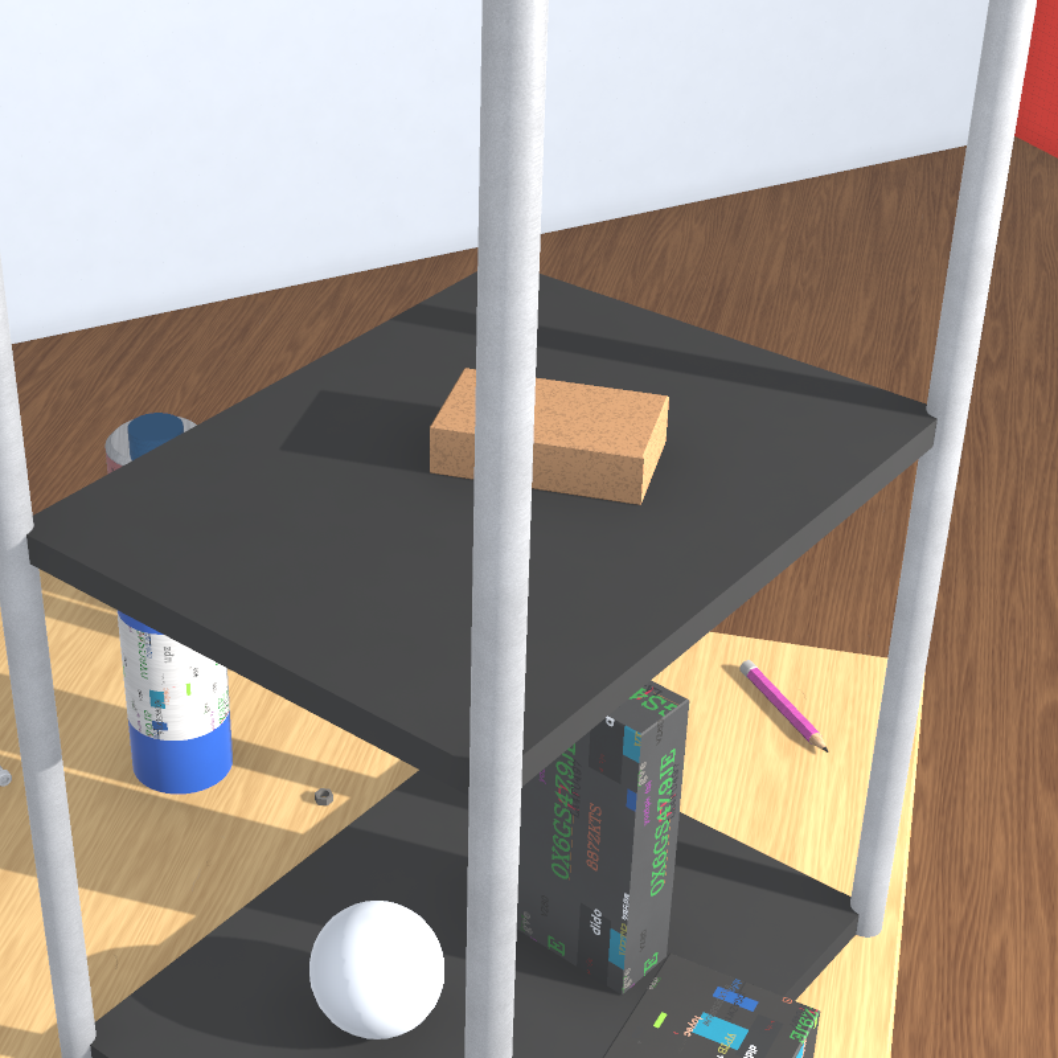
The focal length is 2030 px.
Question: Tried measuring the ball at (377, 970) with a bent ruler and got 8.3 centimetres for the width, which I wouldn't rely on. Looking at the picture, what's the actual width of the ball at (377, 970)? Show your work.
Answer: Depth: about 98.2 cm
Opposite edges: (310, 970), (443, 970)
Apparent span = 443 - 310 = 133 px
True span = depth * apparent span / focal length = 98.2 * 133 / 2030 = 6.4 cm
